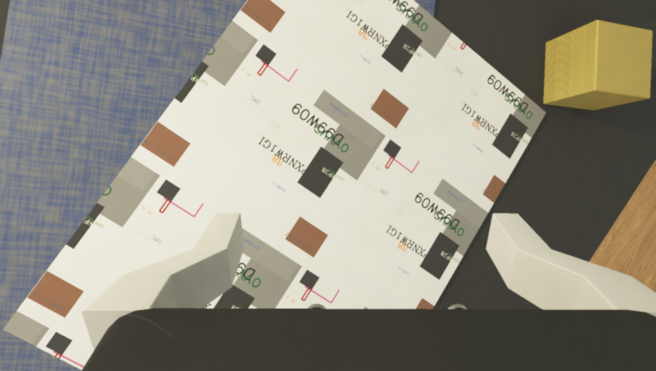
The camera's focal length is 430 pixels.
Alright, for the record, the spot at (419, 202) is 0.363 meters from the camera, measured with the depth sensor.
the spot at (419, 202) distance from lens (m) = 0.363
